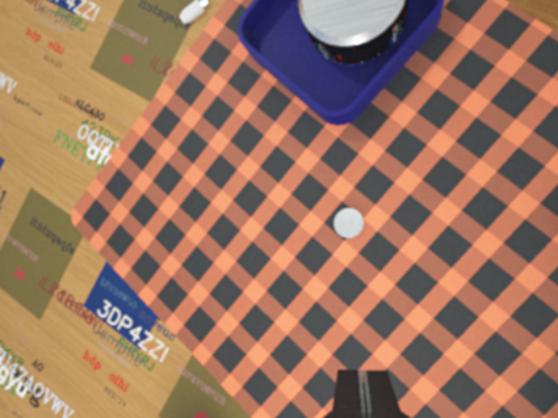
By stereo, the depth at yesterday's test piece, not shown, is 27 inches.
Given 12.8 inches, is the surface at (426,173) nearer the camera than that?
yes

